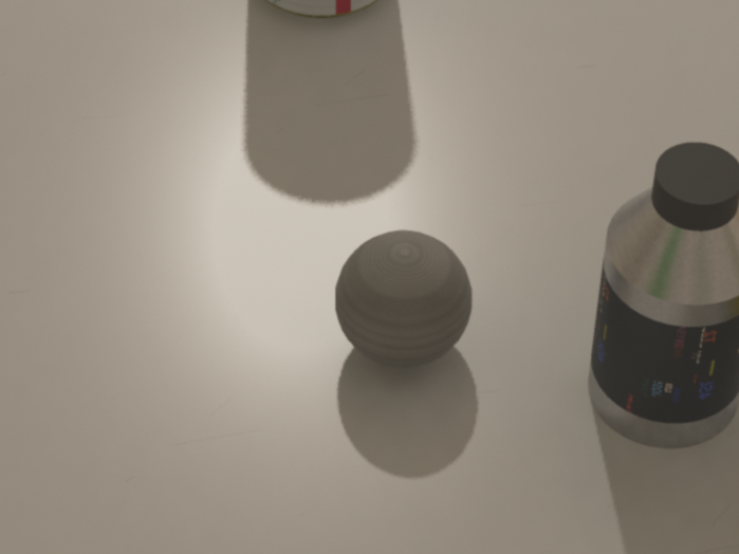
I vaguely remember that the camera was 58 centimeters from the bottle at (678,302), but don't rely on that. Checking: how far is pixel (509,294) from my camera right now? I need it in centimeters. 85.6
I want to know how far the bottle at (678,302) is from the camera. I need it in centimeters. 74.6
